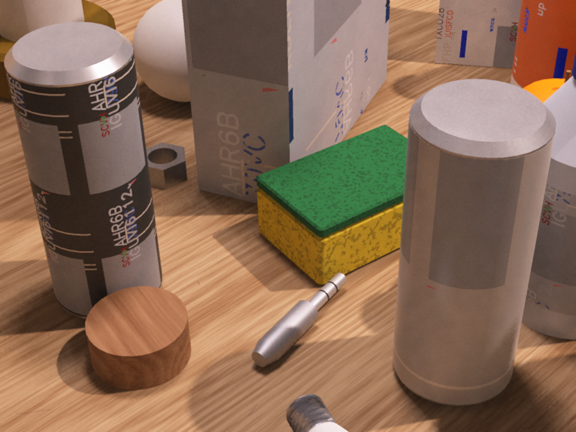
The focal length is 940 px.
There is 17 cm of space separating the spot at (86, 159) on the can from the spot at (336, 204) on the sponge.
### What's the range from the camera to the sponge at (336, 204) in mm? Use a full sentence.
The distance from the camera to the sponge at (336, 204) is 606 mm.

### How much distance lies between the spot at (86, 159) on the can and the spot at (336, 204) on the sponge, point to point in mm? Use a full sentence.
Measured in 3D, the distance from the spot at (86, 159) on the can to the spot at (336, 204) on the sponge is 170 mm.

